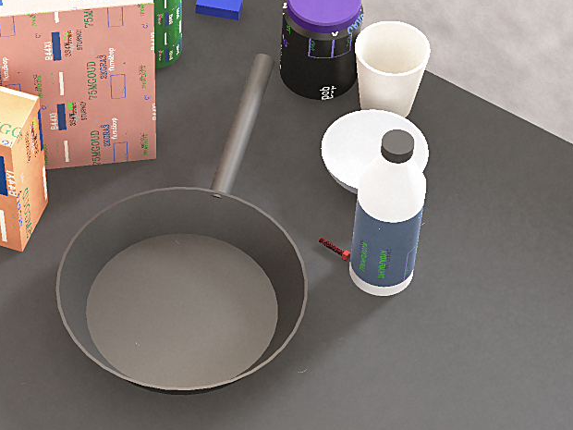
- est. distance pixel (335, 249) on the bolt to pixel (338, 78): 0.2 meters.
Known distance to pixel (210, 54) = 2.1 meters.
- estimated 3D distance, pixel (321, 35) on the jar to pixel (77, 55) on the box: 0.3 meters.
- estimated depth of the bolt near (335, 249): 1.9 meters.
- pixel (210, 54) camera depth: 2.1 meters.
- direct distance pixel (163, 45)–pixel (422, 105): 0.3 meters.
